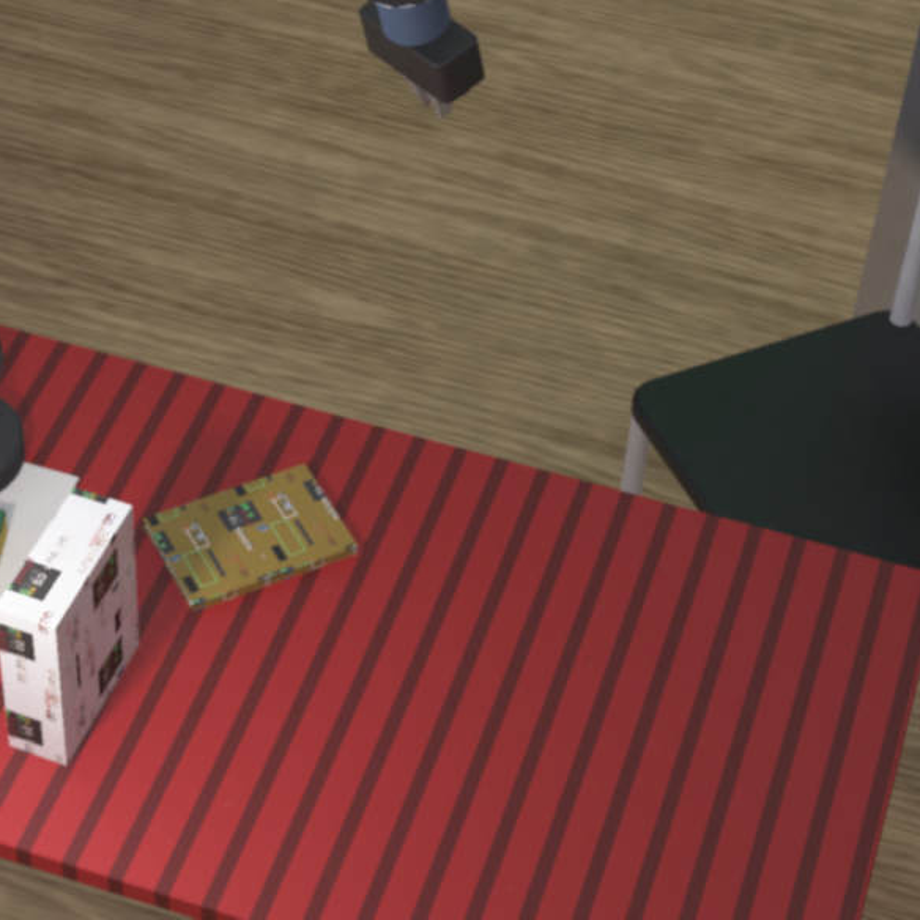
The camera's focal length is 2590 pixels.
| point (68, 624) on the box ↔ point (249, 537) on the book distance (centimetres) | 34 |
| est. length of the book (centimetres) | 18 |
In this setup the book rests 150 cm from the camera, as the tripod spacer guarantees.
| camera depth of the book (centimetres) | 150 |
